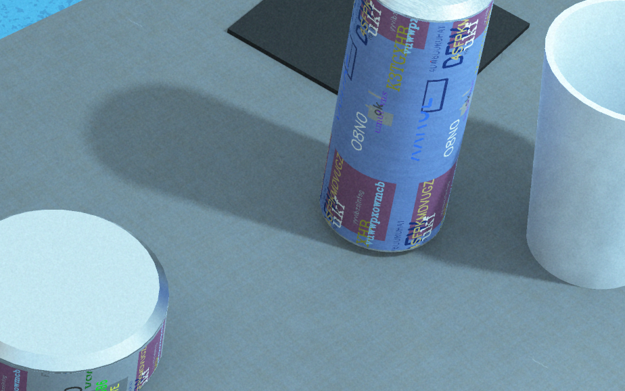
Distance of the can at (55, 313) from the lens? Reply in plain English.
About 98cm from the camera.

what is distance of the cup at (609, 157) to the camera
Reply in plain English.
Maybe 101.2cm.

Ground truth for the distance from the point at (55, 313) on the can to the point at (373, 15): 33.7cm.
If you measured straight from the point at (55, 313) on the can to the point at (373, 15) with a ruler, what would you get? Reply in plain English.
Straight line: 33.7cm.

